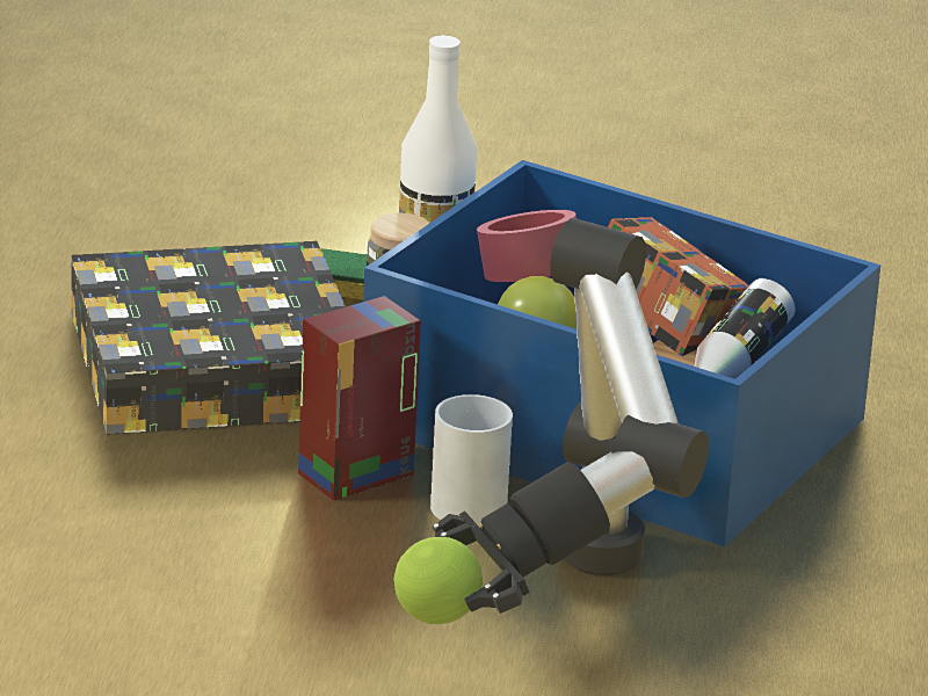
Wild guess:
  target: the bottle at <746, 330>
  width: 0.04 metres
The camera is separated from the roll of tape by 3.67 metres.
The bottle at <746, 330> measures 0.05 metres across.
